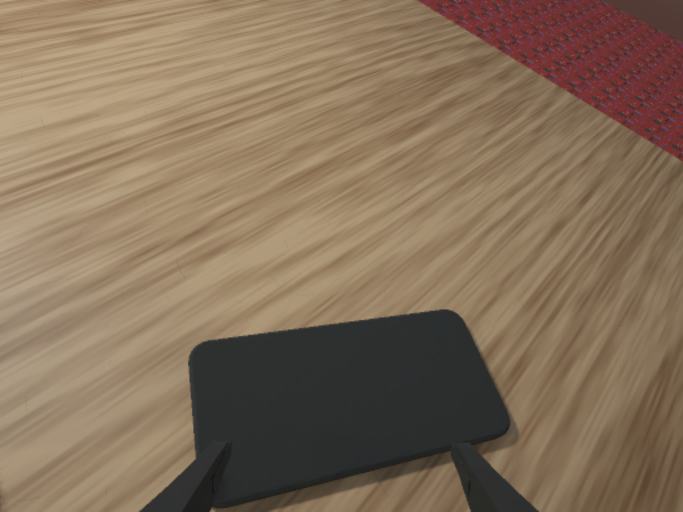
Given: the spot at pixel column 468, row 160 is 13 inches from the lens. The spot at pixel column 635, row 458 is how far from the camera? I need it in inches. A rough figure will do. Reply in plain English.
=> 8 inches.
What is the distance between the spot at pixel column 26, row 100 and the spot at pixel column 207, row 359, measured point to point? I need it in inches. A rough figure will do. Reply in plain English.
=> I get 8 inches.
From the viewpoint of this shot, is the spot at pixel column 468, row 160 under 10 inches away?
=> no
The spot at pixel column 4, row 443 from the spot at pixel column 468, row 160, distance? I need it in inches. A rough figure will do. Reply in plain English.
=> I get 12 inches.
